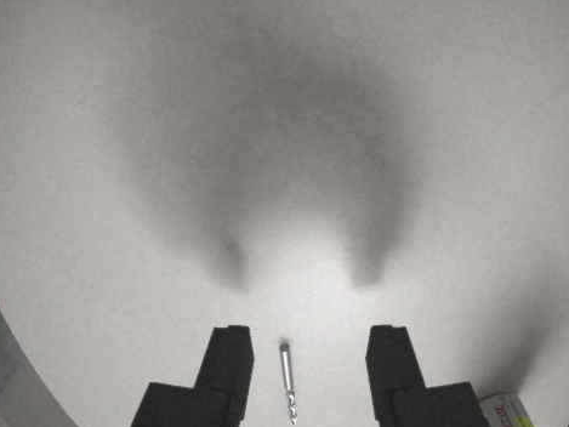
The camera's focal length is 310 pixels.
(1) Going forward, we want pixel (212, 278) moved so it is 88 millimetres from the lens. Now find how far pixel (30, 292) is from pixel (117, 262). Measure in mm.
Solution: 77 millimetres
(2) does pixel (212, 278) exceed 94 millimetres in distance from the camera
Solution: Yes
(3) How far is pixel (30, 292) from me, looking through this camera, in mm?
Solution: 129 millimetres
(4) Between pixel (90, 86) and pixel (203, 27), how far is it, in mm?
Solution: 46 millimetres
